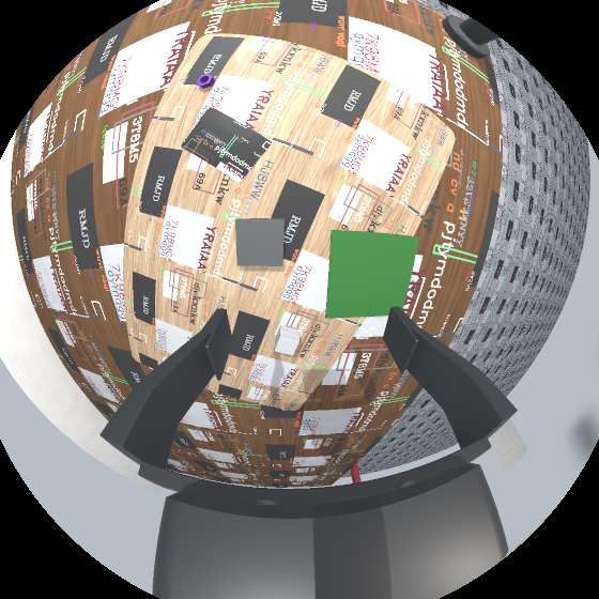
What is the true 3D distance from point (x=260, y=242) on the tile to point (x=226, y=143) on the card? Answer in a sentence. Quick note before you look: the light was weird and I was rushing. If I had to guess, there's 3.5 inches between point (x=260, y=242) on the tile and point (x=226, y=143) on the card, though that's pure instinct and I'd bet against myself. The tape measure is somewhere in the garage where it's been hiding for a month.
Measured point to point, point (x=260, y=242) on the tile and point (x=226, y=143) on the card are 4.5 inches apart.

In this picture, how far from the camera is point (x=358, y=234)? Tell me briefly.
Measured from the camera, point (x=358, y=234) is 8.2 inches away.

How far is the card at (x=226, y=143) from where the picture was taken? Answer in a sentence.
The camera is separated from the card at (x=226, y=143) by 6.1 inches.

